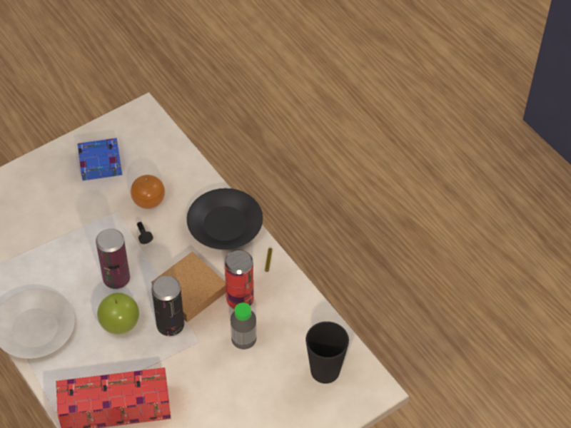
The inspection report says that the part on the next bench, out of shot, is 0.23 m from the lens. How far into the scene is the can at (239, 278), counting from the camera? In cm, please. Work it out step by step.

Real size ≈ 5.0 cm
Endpoints: (226, 279), (253, 279)
Size in pixels = 253 - 226 = 27 px
Focal length ≈ 1290 px
Distance = focal length * real size / size in pixels = 1290 * 5.0 / 27 = 238.9 cm
